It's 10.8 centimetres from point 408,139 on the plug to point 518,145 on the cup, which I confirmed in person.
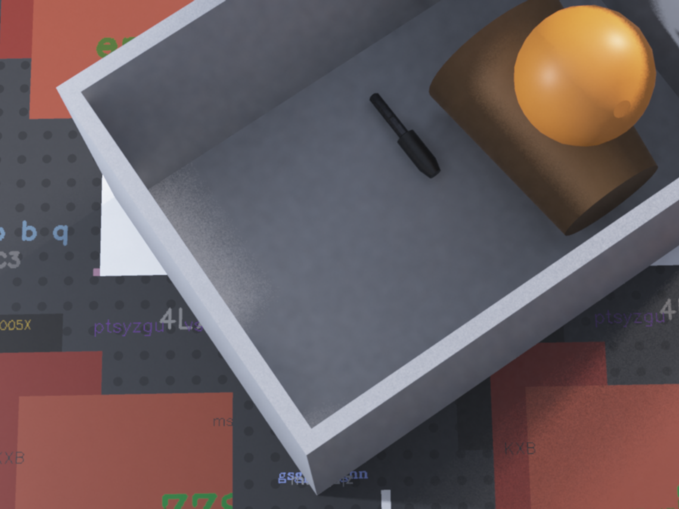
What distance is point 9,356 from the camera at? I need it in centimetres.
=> 112.5 cm.
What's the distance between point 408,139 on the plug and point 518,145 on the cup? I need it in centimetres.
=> 10.8 cm.
